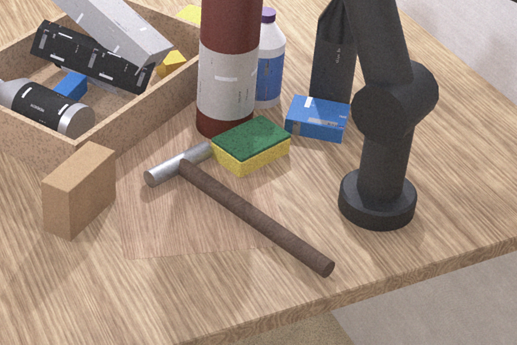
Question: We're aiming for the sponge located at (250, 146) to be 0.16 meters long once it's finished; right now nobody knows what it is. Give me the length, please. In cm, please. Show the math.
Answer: Distance ≈ 143.8 cm
Edge pixels: (217, 162), (283, 129)
Size in the image = √((283 − 217)² + (162 − 129)²) = 74 px
Focal length ≈ 970 px
Physical size = distance × size in the image / focal length = 143.8 × 74 / 970 = 11.0 cm
